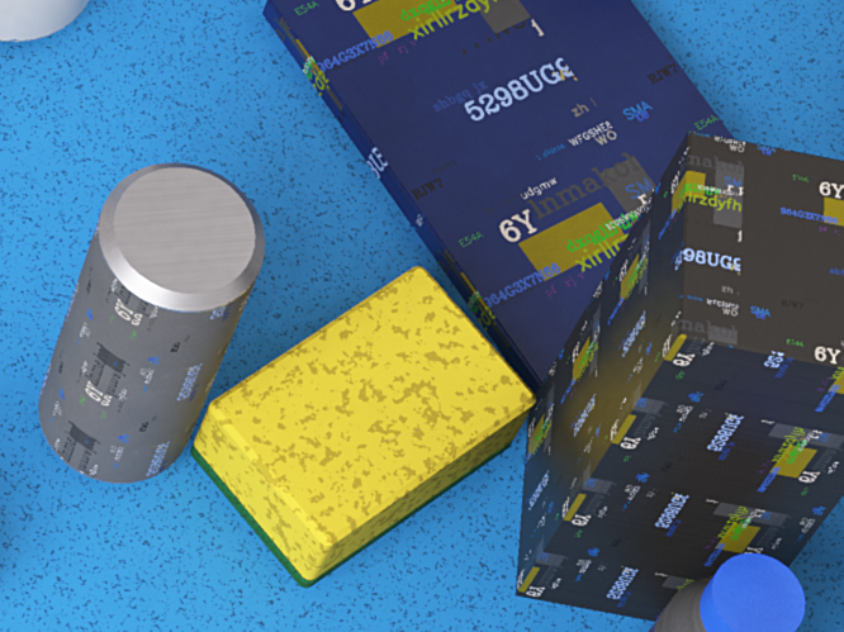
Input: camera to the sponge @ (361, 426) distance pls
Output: ~1.32 m
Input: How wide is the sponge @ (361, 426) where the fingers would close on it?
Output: ~0.07 m
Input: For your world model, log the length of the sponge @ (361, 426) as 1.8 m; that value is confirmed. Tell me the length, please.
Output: It looks closer to 0.1 m, so I'd double-check that 1.8 m.
